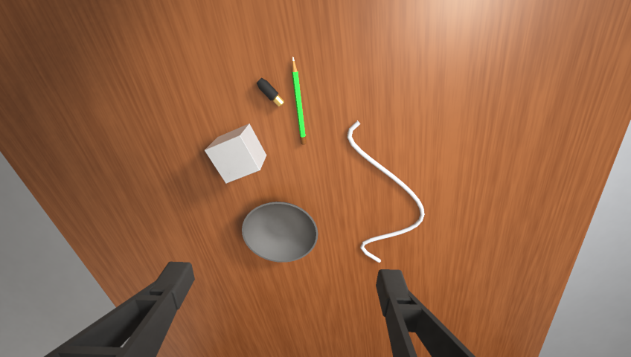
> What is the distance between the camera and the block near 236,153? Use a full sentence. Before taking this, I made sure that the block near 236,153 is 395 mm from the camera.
The camera sees the block near 236,153 at a depth of 395 mm.
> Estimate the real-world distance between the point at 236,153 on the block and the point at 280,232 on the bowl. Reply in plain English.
Straight-line distance, the point at 236,153 on the block to the point at 280,232 on the bowl: 202 mm.
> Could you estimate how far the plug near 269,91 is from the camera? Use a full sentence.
The scene depth at the plug near 269,91 is 396 mm.
